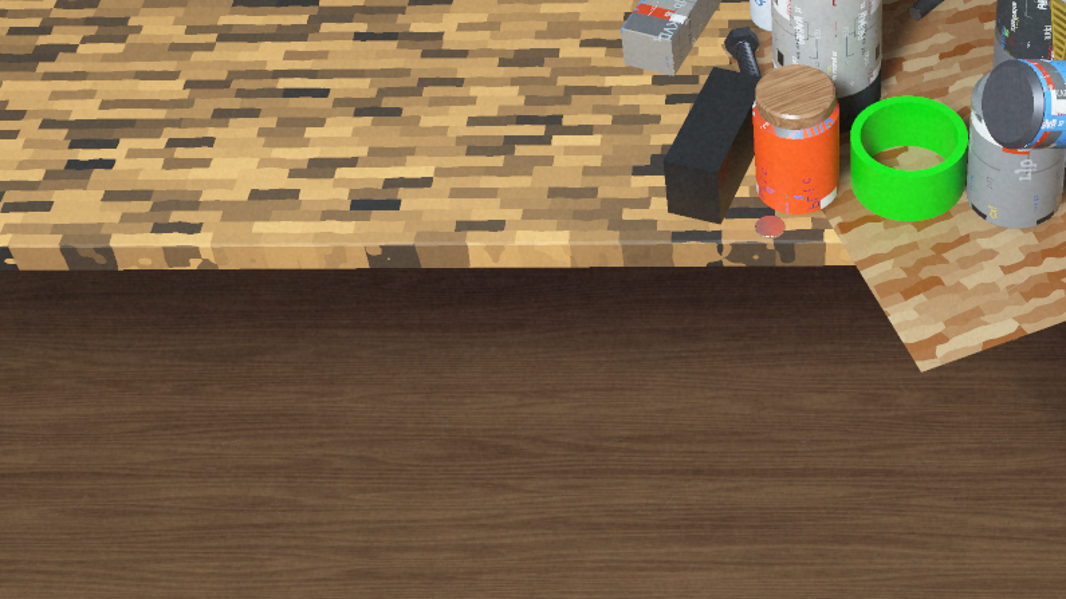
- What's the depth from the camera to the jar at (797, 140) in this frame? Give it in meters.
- 1.42 metres
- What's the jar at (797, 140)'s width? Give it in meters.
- 0.06 metres
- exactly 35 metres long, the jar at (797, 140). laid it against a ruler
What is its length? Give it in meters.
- That 35 metres doesn't fit this picture. I'd estimate 0.12 metres.
